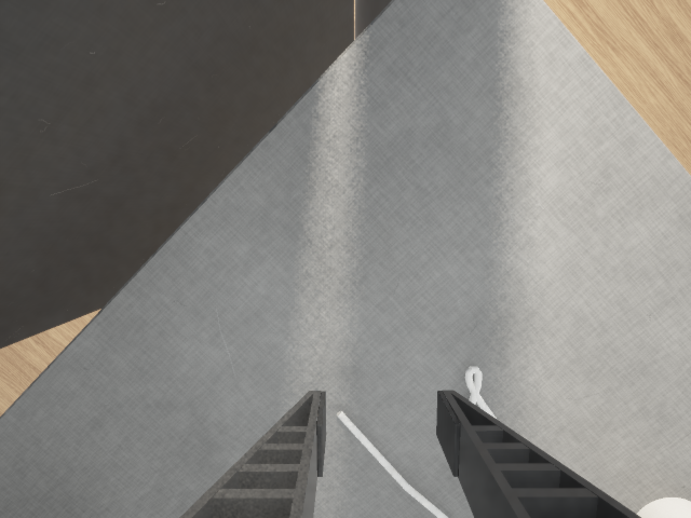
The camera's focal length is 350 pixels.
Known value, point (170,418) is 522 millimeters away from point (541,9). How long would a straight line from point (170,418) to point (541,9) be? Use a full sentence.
A string stretched from point (170,418) to point (541,9) would measure 522 millimeters.

